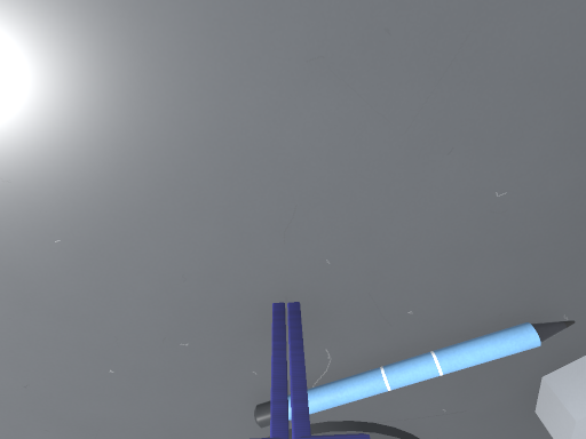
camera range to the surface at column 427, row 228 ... 0.1 meters.
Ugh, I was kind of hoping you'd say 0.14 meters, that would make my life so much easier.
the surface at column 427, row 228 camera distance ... 0.1 meters.
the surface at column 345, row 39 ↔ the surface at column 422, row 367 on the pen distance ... 0.1 meters.
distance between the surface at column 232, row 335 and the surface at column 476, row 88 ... 0.1 meters.
